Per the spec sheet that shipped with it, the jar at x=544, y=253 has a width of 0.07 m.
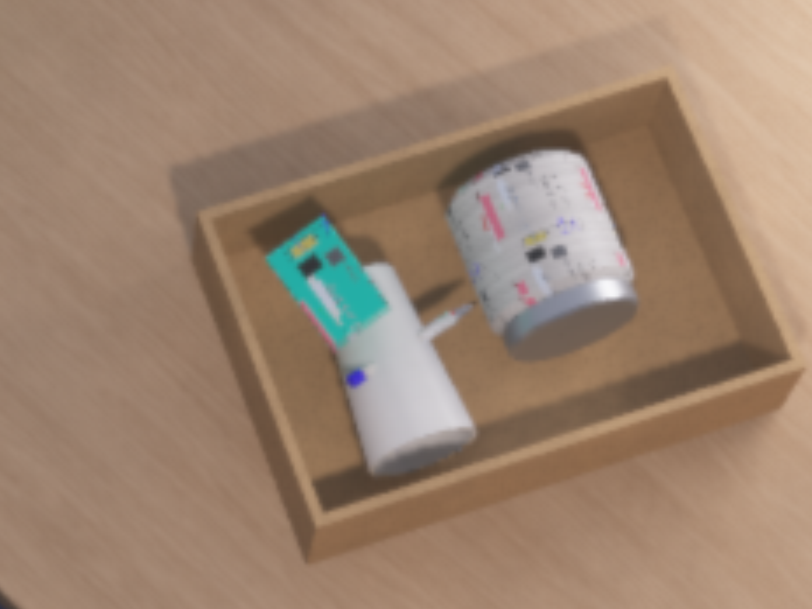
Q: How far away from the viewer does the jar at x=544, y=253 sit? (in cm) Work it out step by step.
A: True size ~ 7.0 cm (your figure)
Endpoints: (473, 285), (611, 226)
Size in the image = sqrt((611 - 473)**2 + (285 - 226)**2) = 150 px
Focal length ~ 3420 px
Distance from the camera = focal length * true size / size in the image = 3420 * 7.0 / 150 = 159.6 cm
